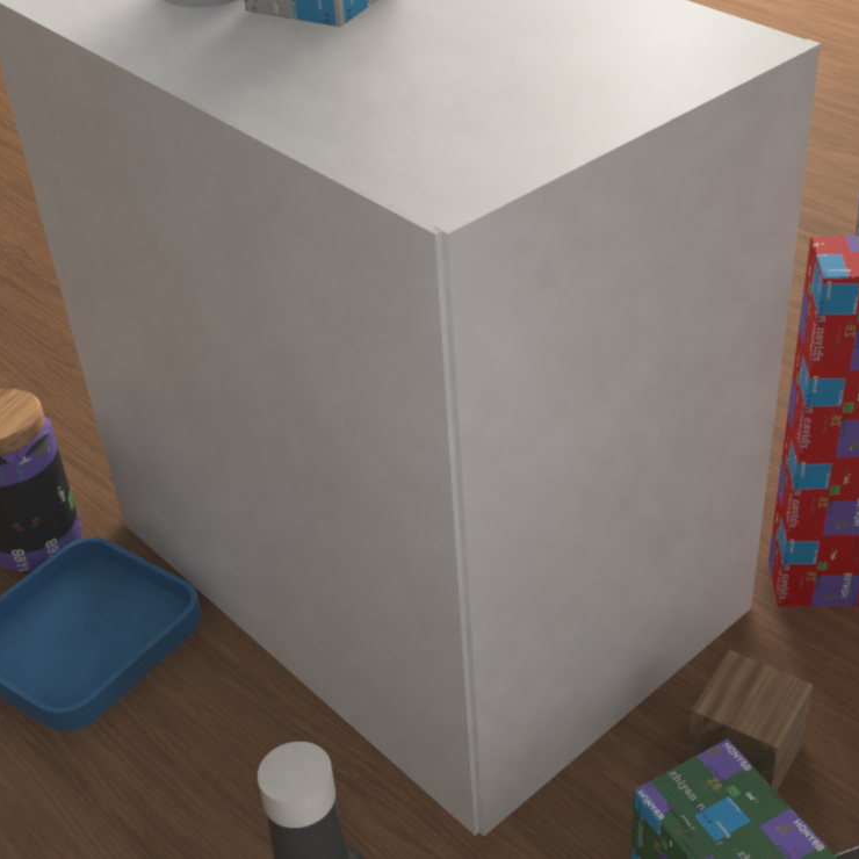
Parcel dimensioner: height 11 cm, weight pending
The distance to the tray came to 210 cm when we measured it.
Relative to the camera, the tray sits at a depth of 210 cm.
